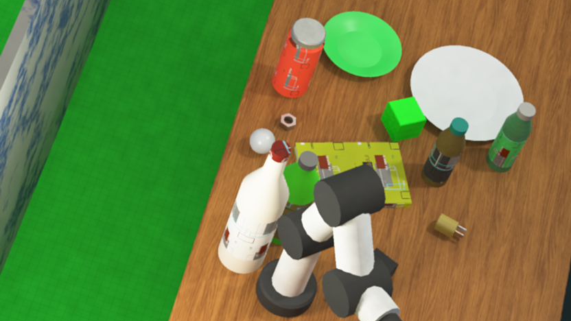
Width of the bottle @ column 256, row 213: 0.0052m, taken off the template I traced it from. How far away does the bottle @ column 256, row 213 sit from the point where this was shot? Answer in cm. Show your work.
0.0052m can't be right, so I'll go by the picture.
Real size: about 7.4 cm
Edges: (236, 197), (281, 215)
Apparent size = sqrt((281 - 236)^2 + (215 - 197)^2) = 48 px
Focal length: about 1910 px
Depth = focal length * real size / apparent size = 1910 * 7.4 / 48 = 294.5 cm
